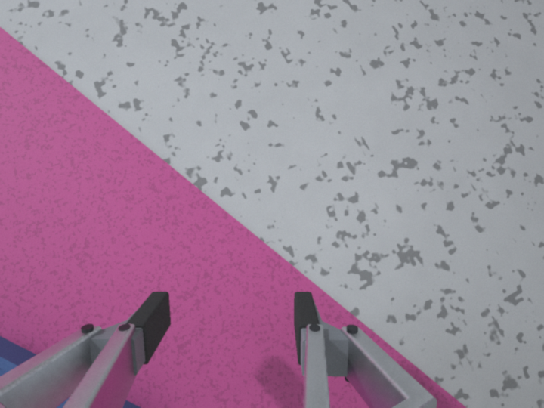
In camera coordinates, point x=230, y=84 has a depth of 23.9 cm.
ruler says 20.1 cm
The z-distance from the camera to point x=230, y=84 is 20.1 cm.
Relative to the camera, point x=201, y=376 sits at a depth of 16.8 cm.
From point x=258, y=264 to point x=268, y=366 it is 5.4 cm.
